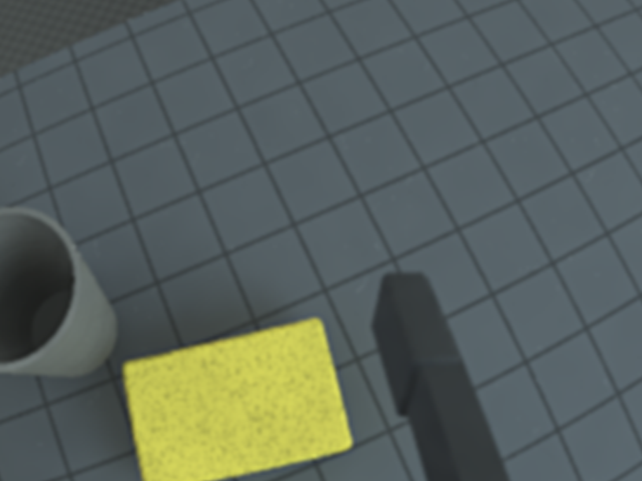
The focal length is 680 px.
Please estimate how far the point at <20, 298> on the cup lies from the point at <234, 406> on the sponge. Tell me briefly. I'd say 13.2 cm.
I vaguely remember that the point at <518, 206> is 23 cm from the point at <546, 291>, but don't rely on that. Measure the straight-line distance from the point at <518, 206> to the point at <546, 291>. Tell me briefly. Roughly 5.2 cm.
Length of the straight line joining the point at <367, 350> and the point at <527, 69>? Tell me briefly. I get 20.8 cm.
